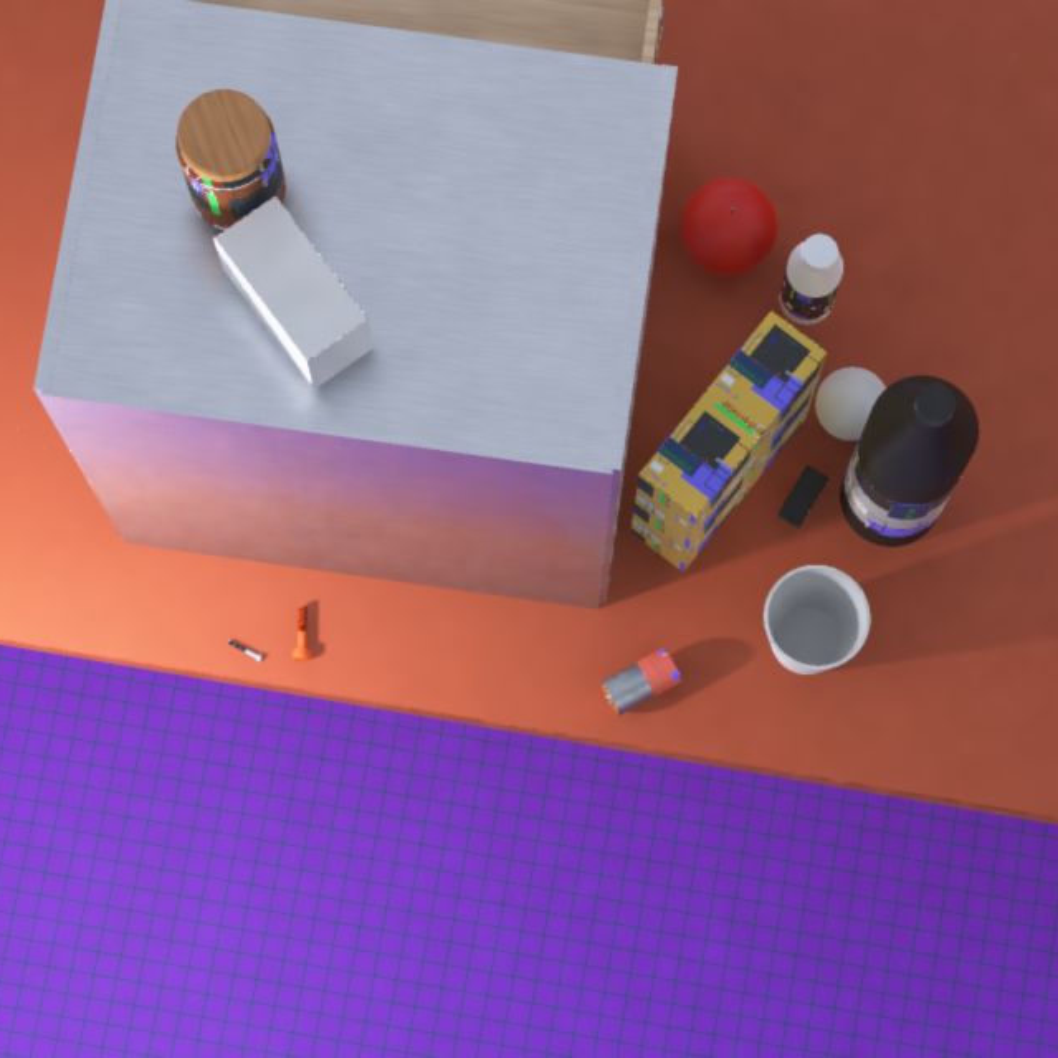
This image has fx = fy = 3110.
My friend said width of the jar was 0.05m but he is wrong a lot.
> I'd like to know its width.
Around 0.07m across.
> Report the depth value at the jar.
It's about 2.12m away.
